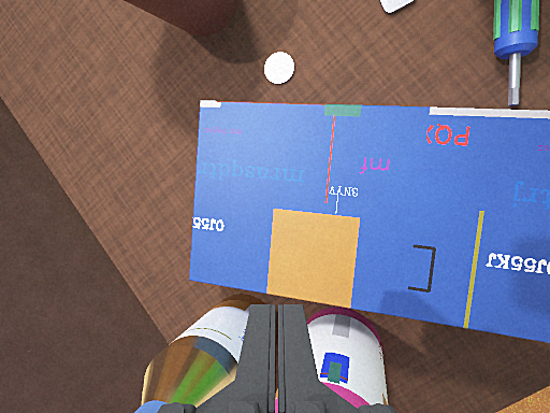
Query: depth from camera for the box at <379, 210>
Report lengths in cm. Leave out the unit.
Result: 19.4
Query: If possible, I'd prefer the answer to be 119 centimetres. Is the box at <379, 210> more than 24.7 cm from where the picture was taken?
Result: no
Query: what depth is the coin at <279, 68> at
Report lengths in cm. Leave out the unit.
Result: 25.3
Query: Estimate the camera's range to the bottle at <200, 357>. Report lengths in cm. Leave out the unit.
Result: 18.2
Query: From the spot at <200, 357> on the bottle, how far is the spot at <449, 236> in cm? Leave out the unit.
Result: 15.1
